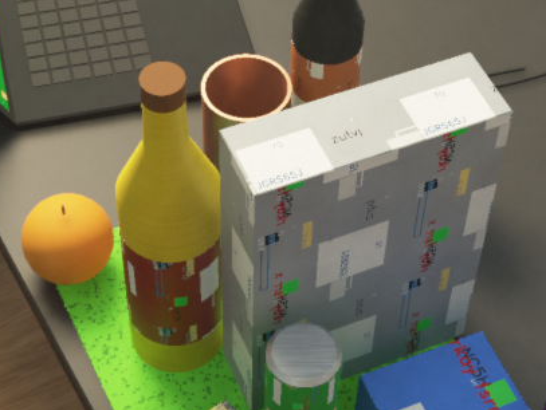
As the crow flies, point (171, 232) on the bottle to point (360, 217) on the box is 13.1cm.
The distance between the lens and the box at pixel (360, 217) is 96.2cm.
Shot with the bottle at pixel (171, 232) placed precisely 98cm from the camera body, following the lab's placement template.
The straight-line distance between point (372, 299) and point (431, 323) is 8.7cm.
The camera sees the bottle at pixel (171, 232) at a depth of 98cm.
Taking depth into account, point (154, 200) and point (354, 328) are 19.9cm apart.
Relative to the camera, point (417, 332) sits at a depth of 111.7cm.
